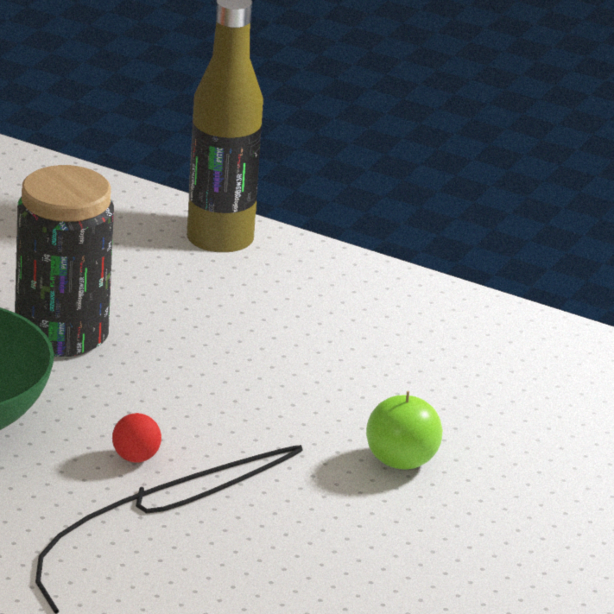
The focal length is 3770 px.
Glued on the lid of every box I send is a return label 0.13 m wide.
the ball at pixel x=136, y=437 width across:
0.04 m
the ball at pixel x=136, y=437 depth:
3.01 m
